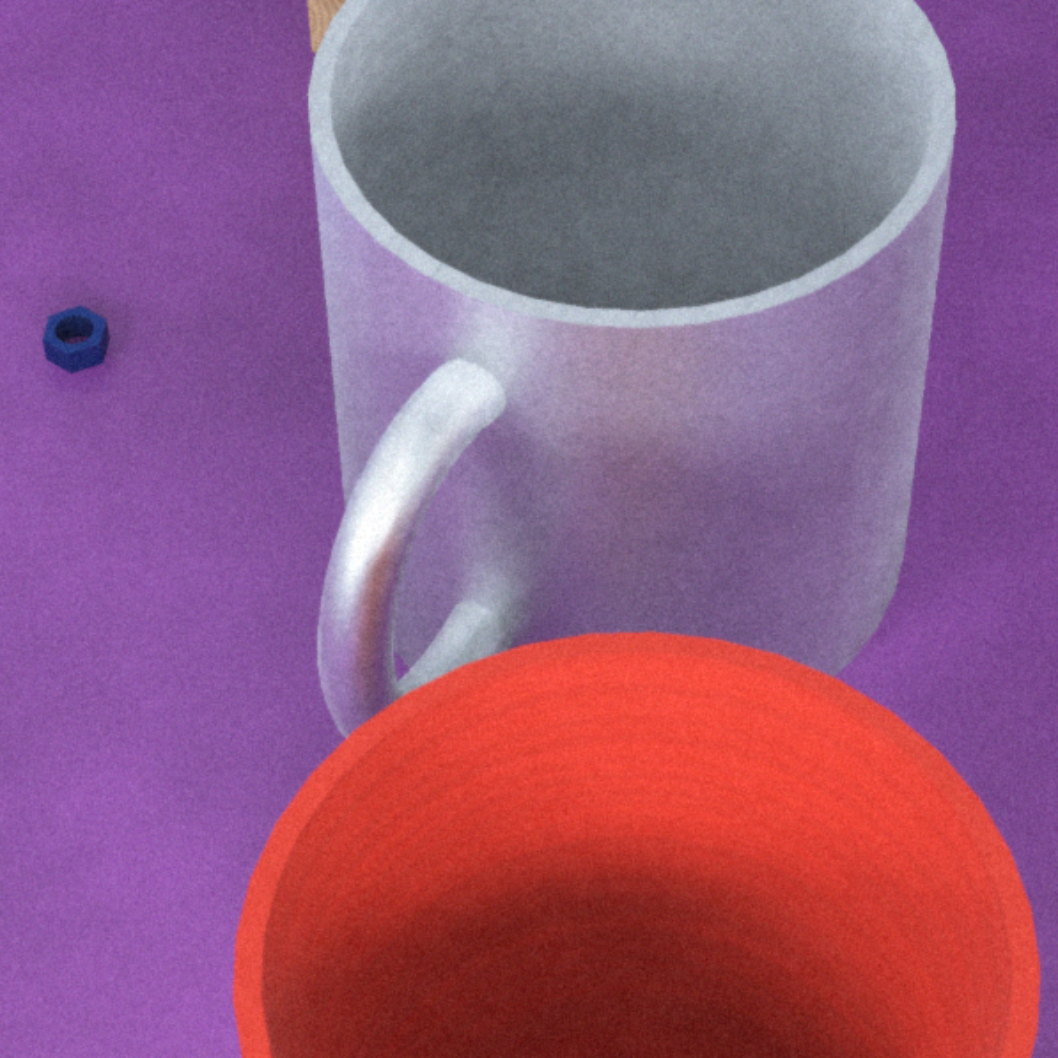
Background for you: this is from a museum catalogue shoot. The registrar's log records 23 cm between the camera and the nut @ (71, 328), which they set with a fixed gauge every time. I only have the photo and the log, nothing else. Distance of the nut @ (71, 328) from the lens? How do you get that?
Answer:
Distance from the camera = 23.0 cm (given)
So the depth is 23.0 cm.
